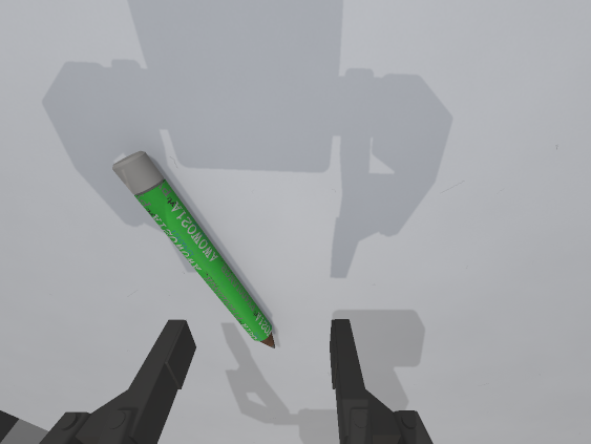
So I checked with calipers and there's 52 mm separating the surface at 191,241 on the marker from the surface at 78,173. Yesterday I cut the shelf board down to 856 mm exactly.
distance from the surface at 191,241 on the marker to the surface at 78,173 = 52 mm
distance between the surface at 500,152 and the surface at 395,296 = 82 mm
